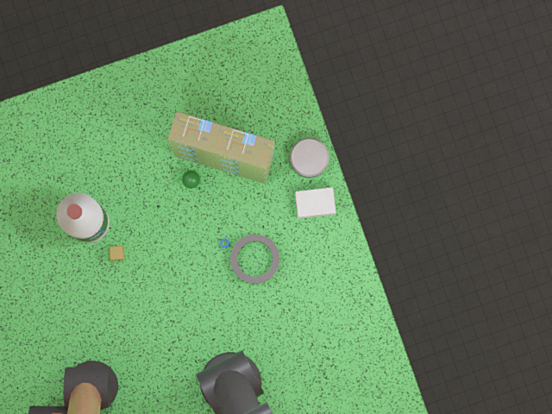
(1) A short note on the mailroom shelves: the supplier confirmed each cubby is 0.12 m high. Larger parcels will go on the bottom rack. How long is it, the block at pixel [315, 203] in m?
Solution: 0.08 m
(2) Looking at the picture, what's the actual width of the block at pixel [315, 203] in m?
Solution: 0.06 m
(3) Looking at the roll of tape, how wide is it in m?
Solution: 0.1 m
